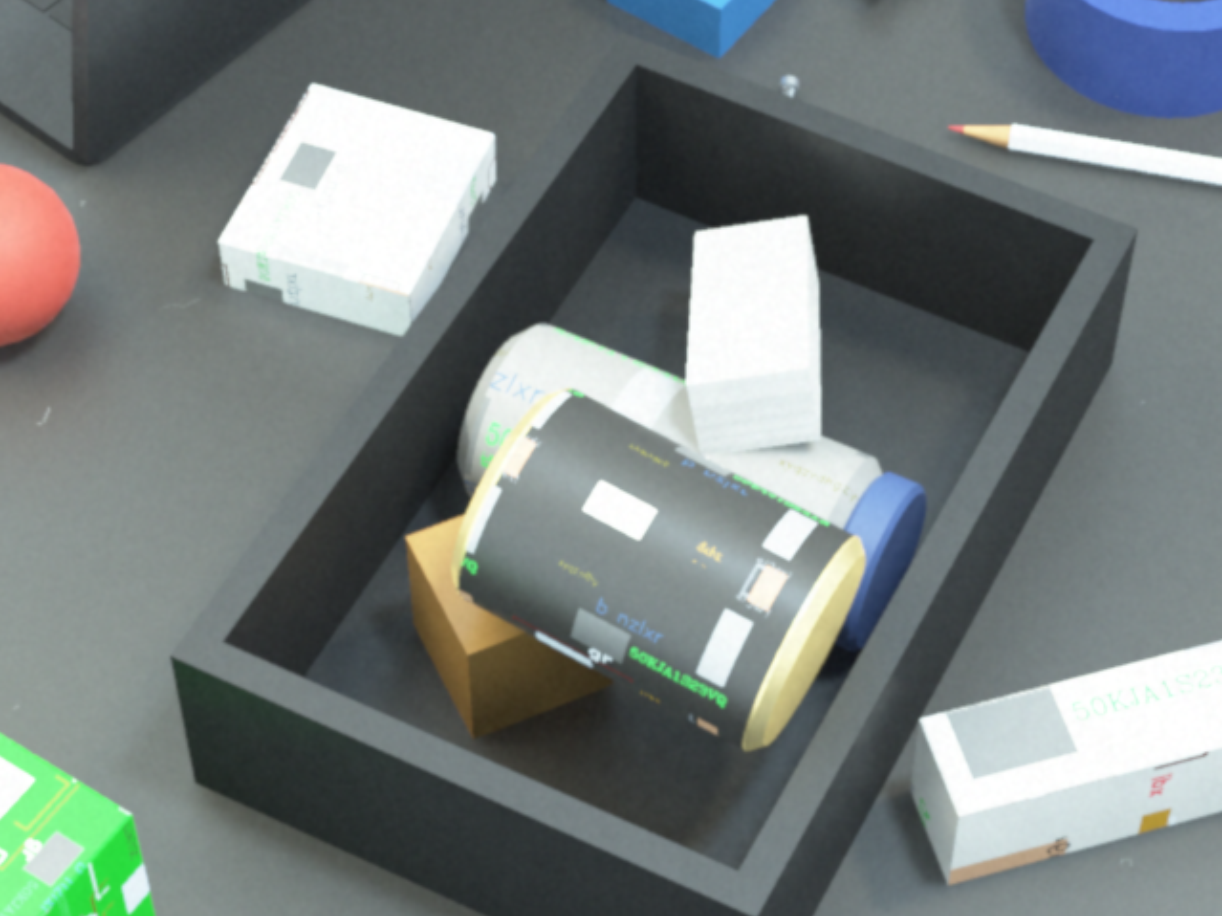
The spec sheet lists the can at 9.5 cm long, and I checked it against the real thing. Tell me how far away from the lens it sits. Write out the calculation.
Physical size = 9.5 cm (as stated)
Endpoints: (485, 478), (825, 656)
Apparent size = sqrt((825 - 485)^2 + (656 - 478)^2) = 384 px
Focal length ≈ 3270 px
Distance from the camera = focal length * physical size / apparent size = 3270 * 9.5 / 384 = 80.9 cm
